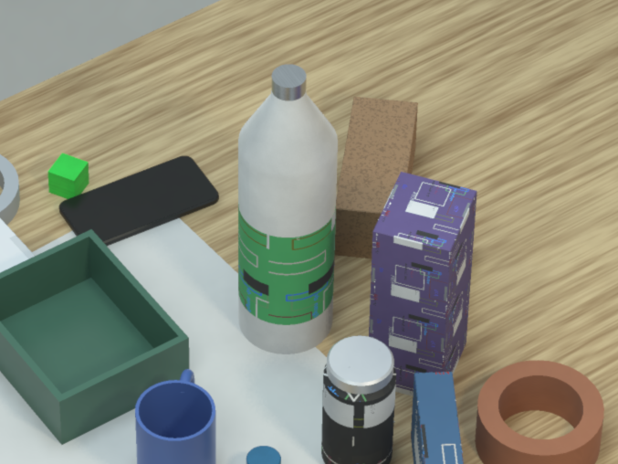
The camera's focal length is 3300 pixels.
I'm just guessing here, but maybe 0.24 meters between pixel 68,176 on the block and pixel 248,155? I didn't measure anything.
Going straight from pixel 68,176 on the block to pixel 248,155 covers 0.33 meters.
